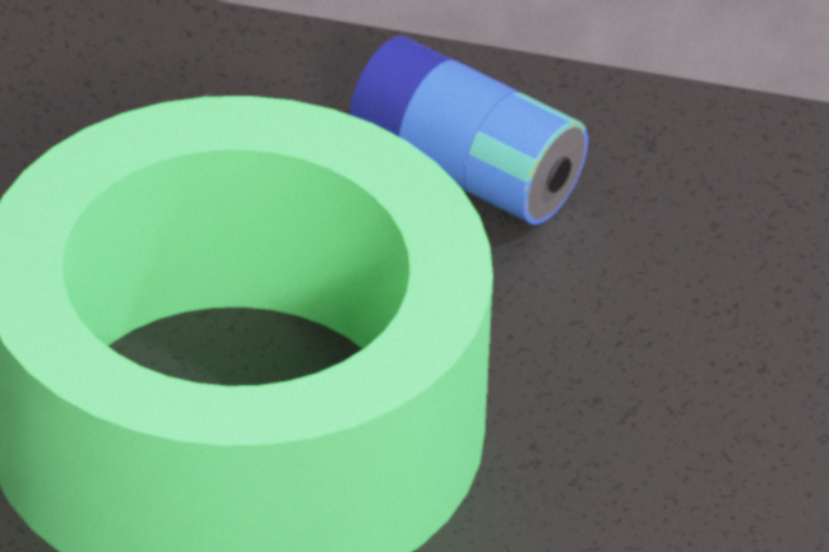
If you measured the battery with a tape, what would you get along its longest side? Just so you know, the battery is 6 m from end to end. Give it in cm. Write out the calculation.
6 m can't be right, so I'll go by the picture.
Depth ≈ 141.1 cm
Endpoints: (360, 75), (574, 182)
Span in pixels = sqrt((574 - 360)^2 + (182 - 75)^2) = 239 px
Focal length ≈ 6100 px
Actual span = depth * span in pixels / focal length = 141.1 * 239 / 6100 = 5.5 cm
